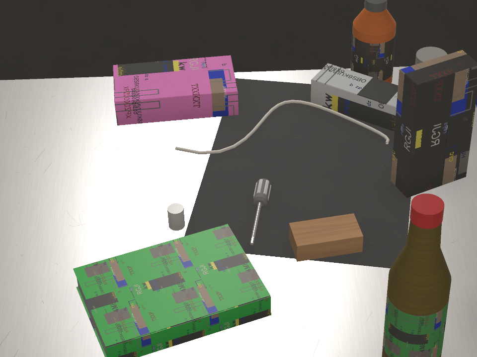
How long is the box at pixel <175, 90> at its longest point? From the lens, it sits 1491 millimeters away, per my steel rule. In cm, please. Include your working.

Distance = 149.1 cm (from the question)
Endpoints: (114, 95), (236, 84)
Size in the image = sqrt((236 - 114)**2 + (95 - 84)**2) = 122 px
Focal length ~ 1100 px
True size = distance * size in the image / focal length = 149.1 * 122 / 1100 = 16.5 cm
